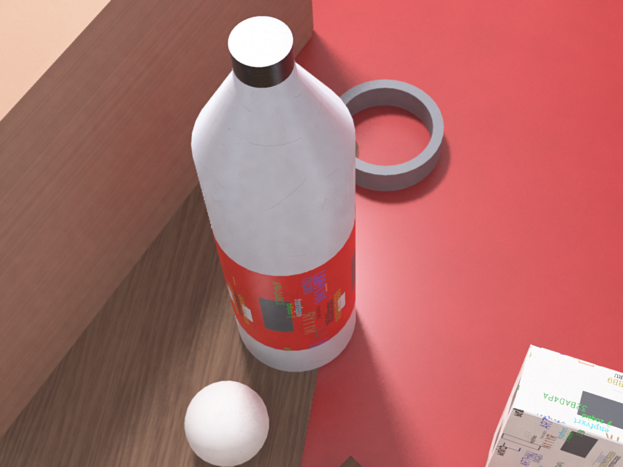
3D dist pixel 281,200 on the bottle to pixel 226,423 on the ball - 19.6 cm.
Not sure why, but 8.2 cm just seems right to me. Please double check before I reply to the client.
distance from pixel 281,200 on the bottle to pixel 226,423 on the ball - 19.6 cm.
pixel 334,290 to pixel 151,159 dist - 17.8 cm.
